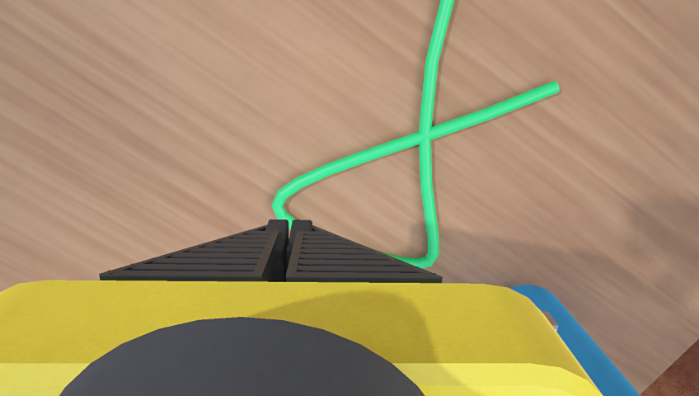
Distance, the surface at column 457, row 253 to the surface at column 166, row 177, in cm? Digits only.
14.6
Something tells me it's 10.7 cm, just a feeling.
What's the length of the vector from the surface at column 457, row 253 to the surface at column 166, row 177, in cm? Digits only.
14.6
